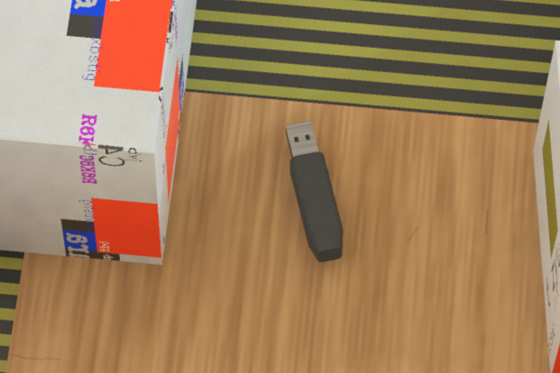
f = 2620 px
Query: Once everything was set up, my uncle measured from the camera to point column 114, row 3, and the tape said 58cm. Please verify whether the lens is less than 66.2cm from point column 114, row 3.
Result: yes
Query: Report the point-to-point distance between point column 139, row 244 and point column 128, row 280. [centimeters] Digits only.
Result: 1.2
